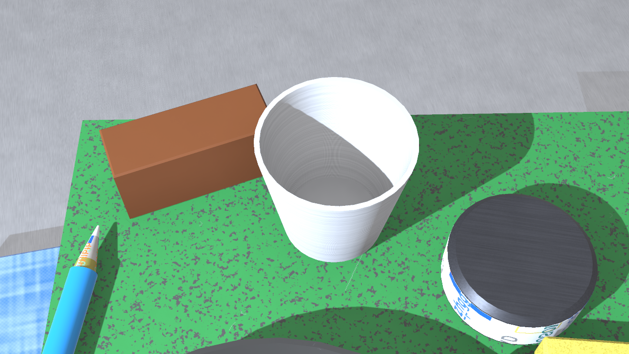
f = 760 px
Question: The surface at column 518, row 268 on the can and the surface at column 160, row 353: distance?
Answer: Just about 20.7 cm.

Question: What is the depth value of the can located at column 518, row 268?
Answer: 42.3 cm.

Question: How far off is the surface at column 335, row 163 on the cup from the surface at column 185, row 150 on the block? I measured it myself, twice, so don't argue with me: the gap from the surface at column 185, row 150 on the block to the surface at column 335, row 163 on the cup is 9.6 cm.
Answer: The answer is 9.6 cm.

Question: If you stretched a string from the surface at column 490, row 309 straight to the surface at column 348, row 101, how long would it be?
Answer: 14.3 cm

